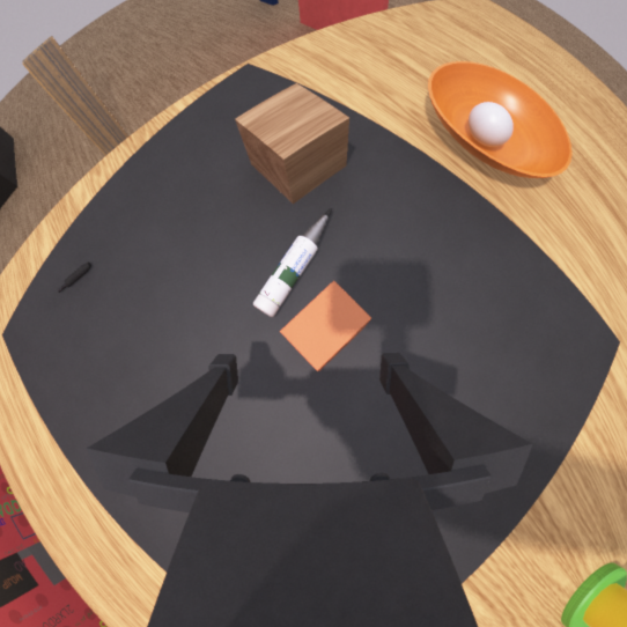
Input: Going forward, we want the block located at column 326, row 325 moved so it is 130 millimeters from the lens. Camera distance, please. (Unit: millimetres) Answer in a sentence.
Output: The block located at column 326, row 325 sits 175 millimeters from the camera.
